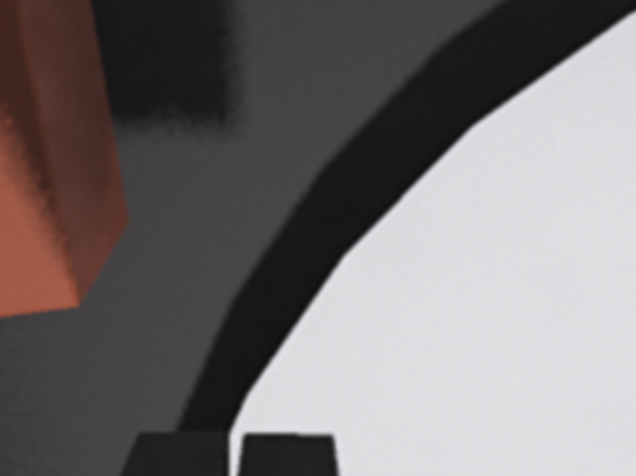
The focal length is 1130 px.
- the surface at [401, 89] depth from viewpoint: 6.2 in
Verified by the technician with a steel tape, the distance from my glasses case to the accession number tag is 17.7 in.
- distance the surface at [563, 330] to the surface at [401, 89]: 1.6 in
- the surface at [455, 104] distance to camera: 6.2 in
